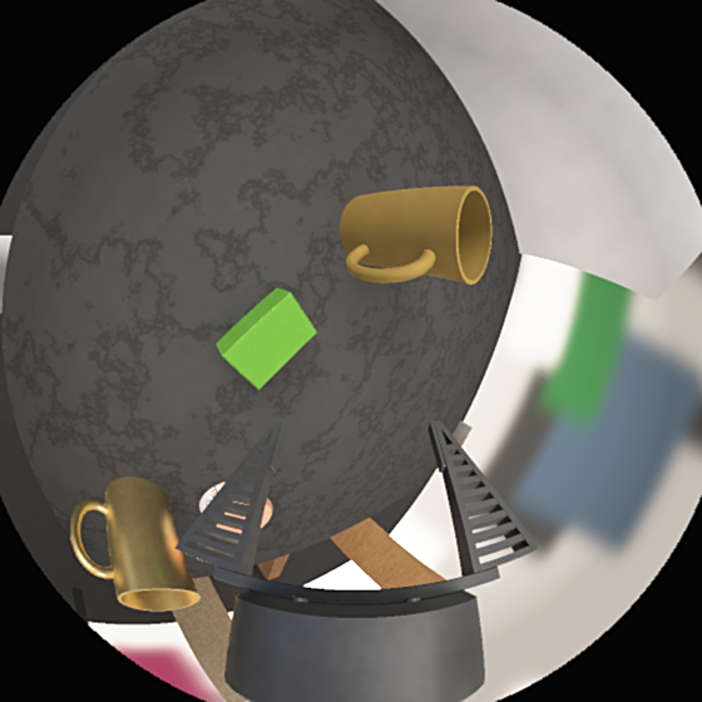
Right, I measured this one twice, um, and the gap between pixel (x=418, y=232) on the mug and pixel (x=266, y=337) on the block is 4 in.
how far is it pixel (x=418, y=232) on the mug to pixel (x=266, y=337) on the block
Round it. 4 in.
